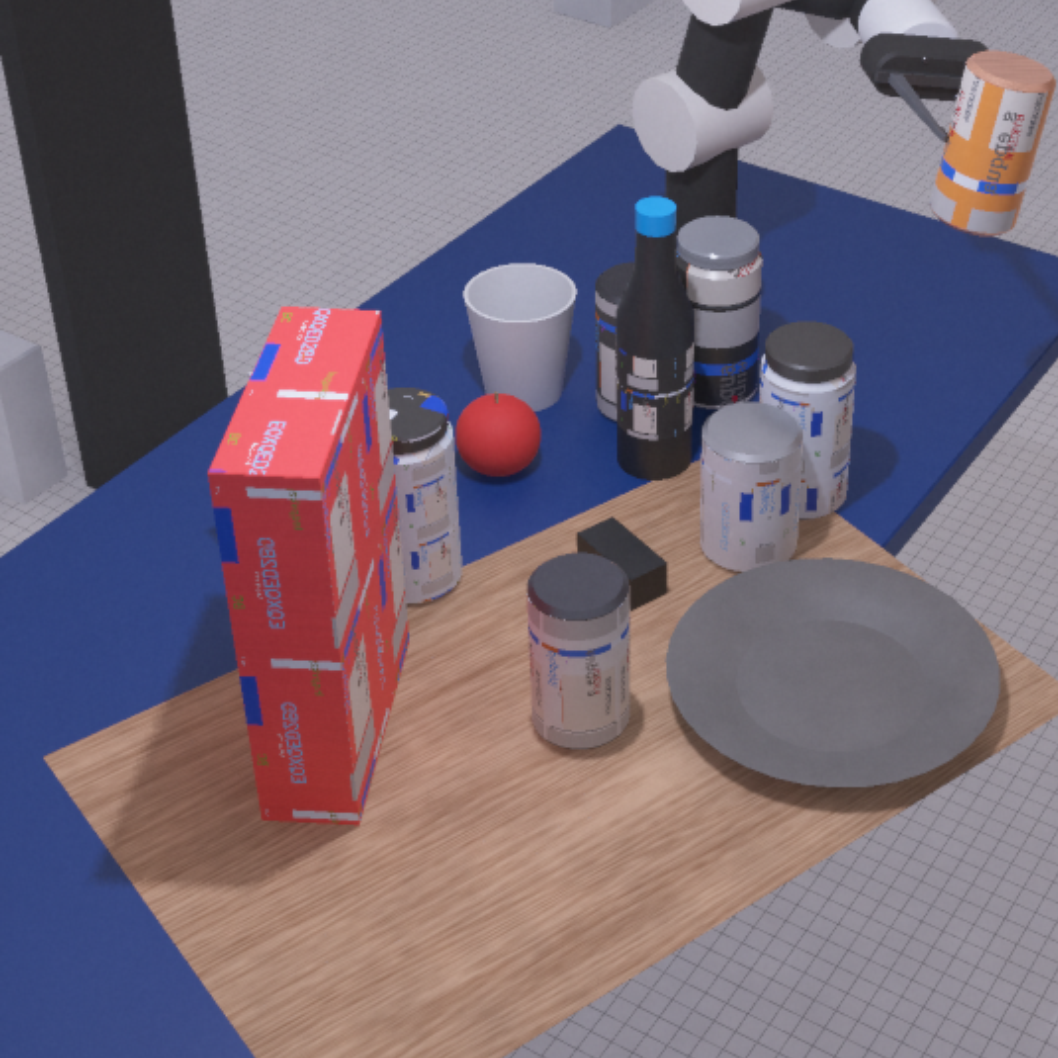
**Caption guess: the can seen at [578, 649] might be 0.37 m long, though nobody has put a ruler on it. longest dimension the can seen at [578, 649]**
about 0.13 m

